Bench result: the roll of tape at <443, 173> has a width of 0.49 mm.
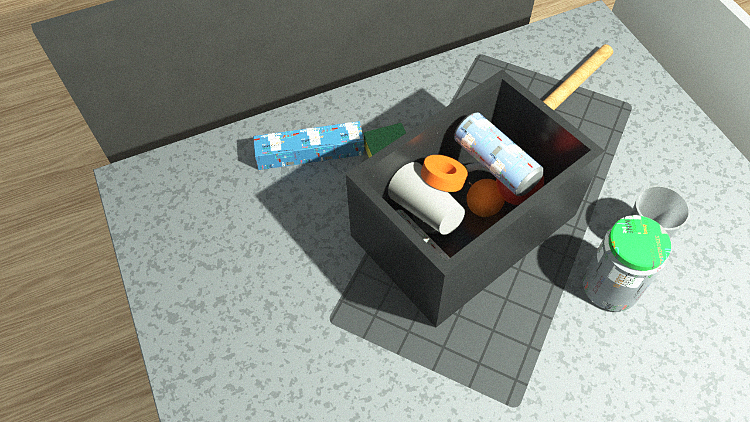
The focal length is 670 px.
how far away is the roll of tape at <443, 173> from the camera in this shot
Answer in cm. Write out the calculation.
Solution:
0.49 mm can't be right, so I'll go by the picture.
Physical size: about 6.2 cm
Edge pixels: (423, 165), (464, 181)
Size in the image = sqrt((464 - 423)^2 + (181 - 165)^2) = 44 px
Distance = focal length * physical size / size in the image = 670 * 6.2 / 44 = 94.4 cm
